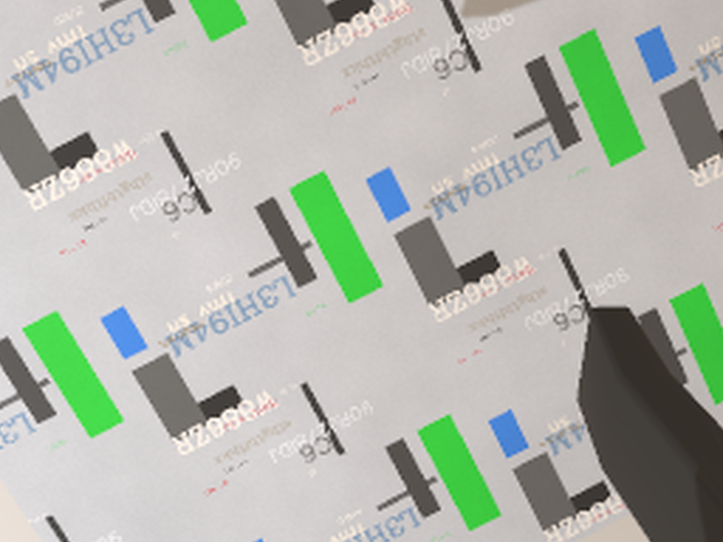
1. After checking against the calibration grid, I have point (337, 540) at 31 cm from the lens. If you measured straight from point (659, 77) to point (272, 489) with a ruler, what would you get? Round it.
It comes to 14 cm.
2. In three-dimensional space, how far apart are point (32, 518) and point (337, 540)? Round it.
8 cm
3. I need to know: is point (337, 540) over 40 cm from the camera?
no
